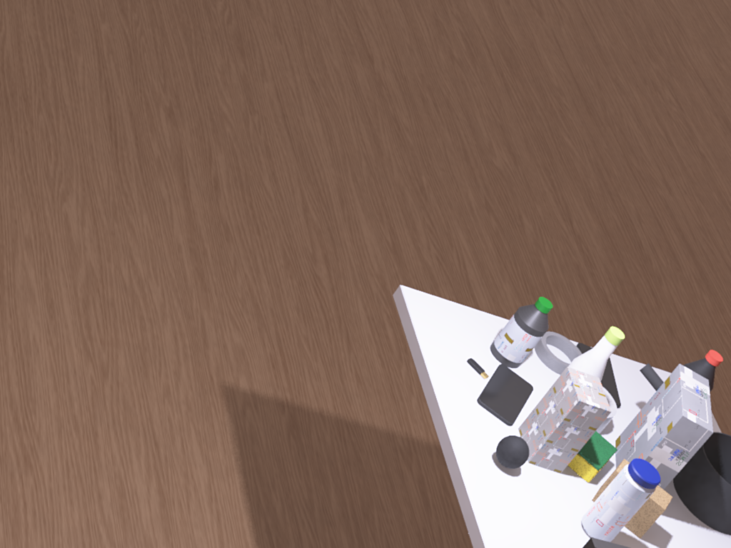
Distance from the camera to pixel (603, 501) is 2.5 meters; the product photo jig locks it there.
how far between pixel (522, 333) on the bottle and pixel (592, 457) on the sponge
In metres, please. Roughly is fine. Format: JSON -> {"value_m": 0.2}
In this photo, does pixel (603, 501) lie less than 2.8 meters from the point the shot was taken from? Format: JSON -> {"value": true}
